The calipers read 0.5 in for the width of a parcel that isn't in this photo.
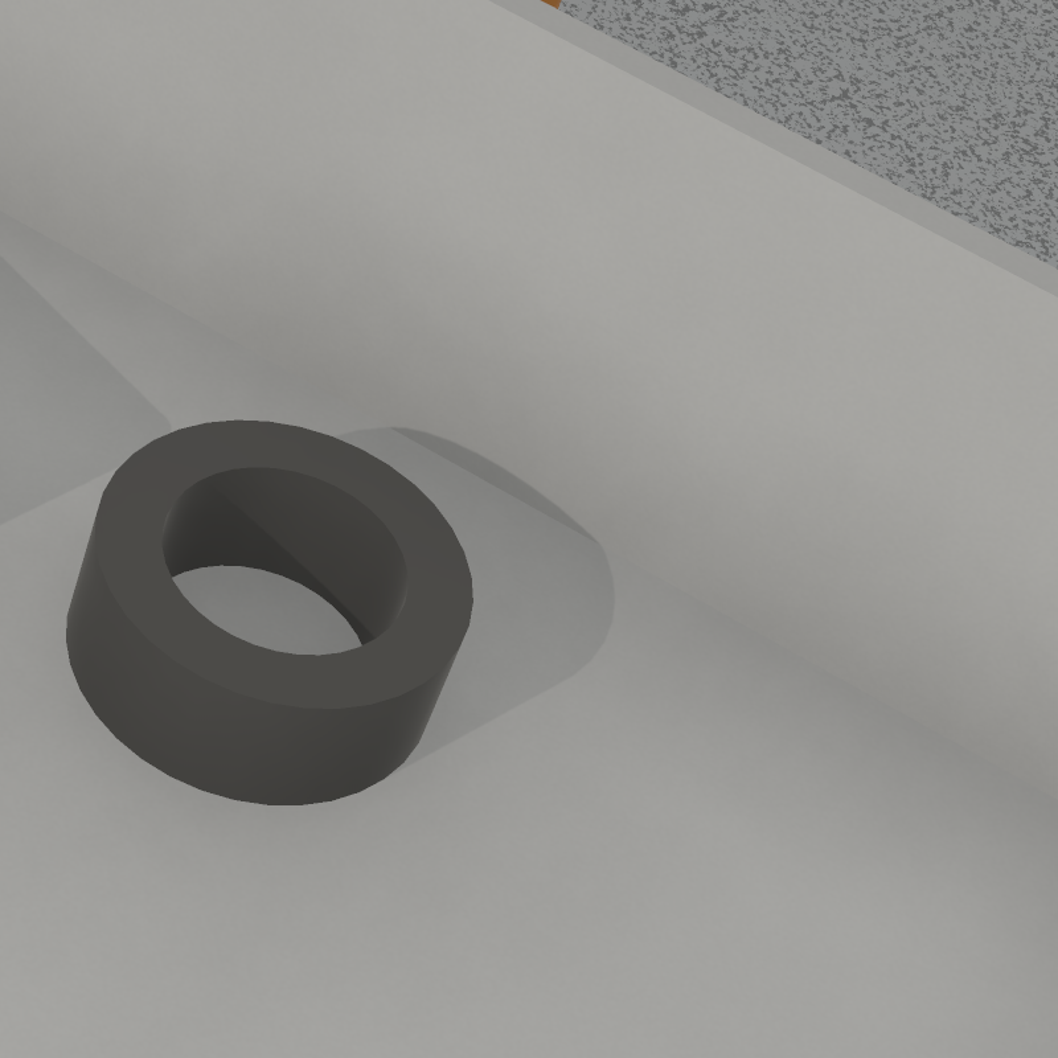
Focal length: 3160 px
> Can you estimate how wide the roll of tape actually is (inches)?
Just about 1.9 in.
